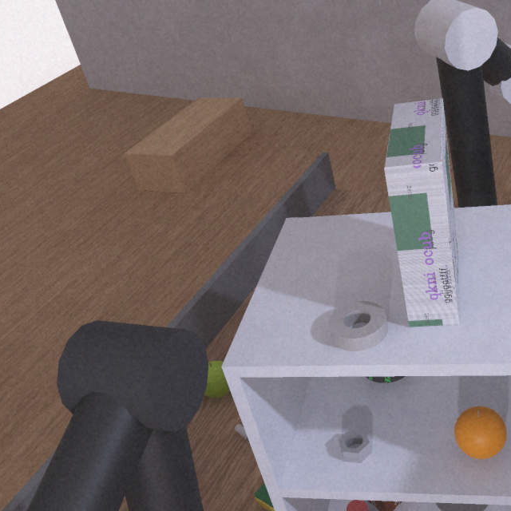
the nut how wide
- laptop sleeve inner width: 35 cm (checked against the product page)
3.9 cm

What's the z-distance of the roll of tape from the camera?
76.8 cm

